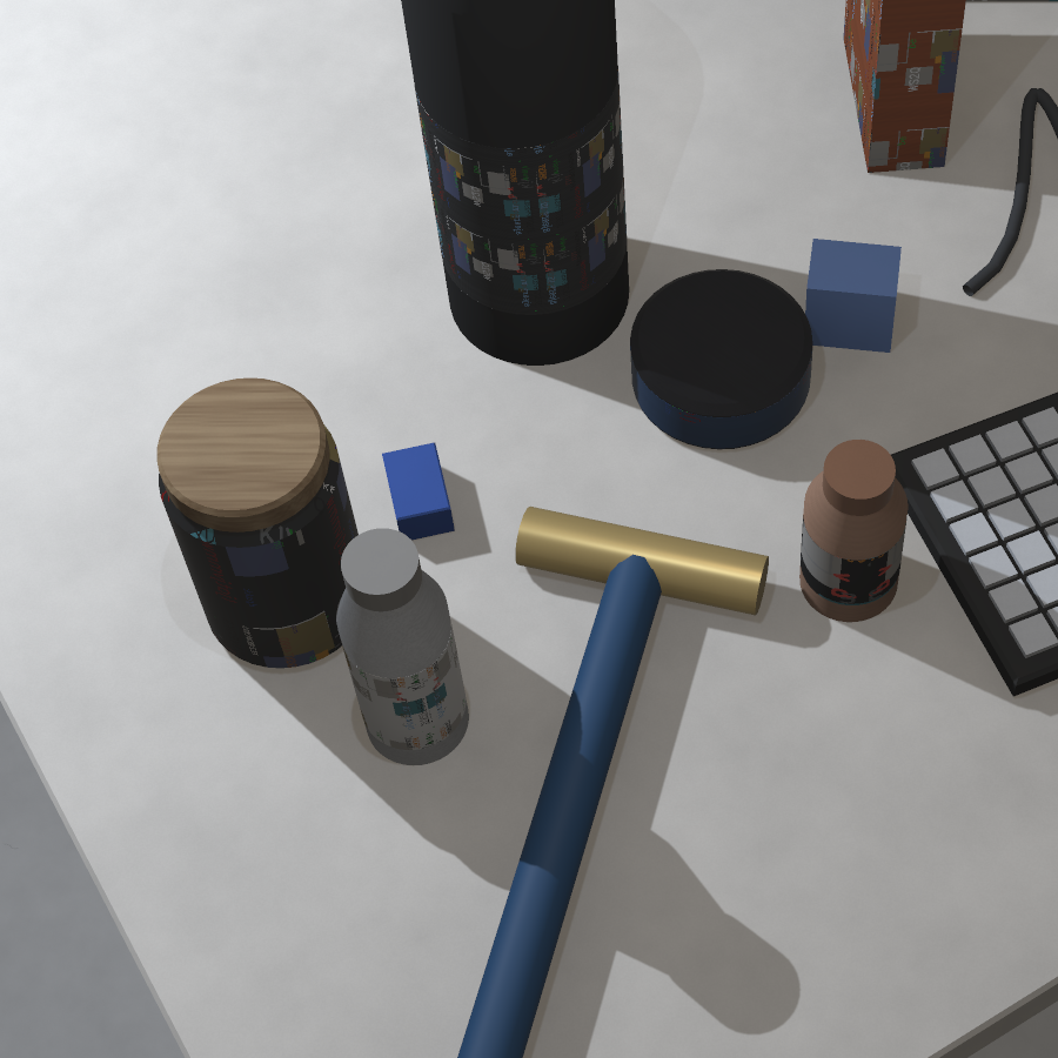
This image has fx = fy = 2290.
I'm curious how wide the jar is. 7.1 cm
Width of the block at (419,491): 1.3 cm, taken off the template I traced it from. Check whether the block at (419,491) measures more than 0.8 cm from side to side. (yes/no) Yes
